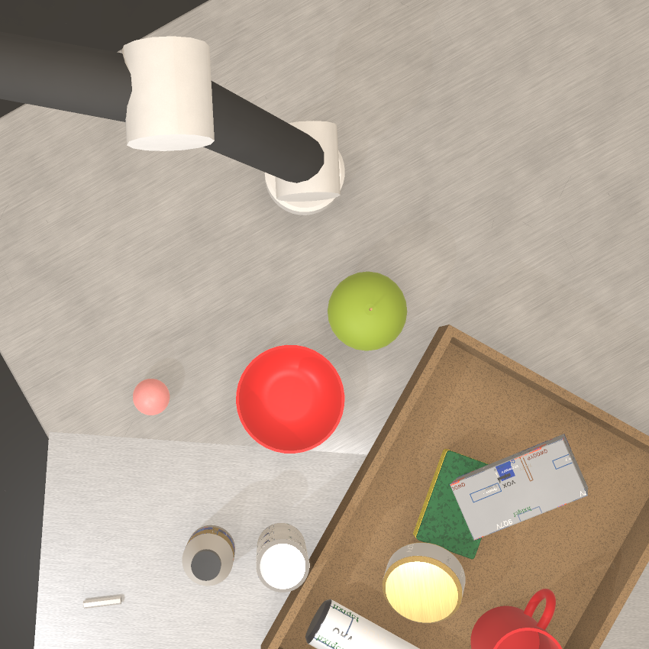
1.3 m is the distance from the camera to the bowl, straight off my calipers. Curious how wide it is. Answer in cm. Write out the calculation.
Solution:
Depth ≈ 130.0 cm (your figure)
Edges: (236, 399), (343, 399)
Apparent size = 343 − 236 = 107 px
Focal length ≈ 1220 px
Physical size = depth × apparent size / focal length = 130.0 × 107 / 1220 = 11.4 cm
